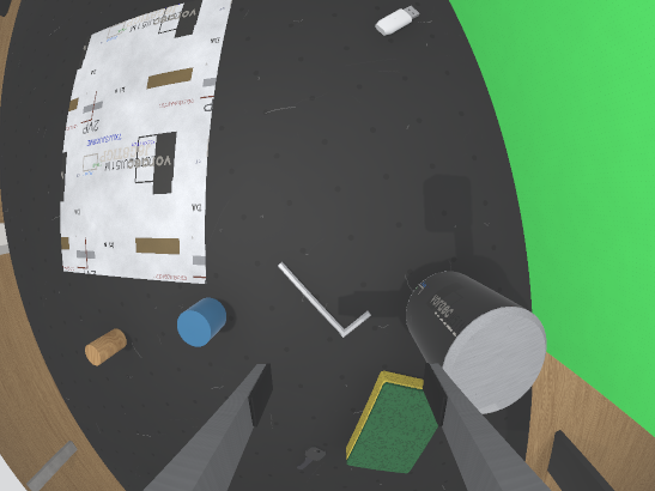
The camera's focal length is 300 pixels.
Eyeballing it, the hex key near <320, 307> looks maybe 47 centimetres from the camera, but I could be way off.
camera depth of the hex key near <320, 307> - 25.2 centimetres
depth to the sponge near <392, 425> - 24 centimetres
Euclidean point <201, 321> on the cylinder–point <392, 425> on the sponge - 19.4 centimetres
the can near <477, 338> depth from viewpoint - 14.2 centimetres
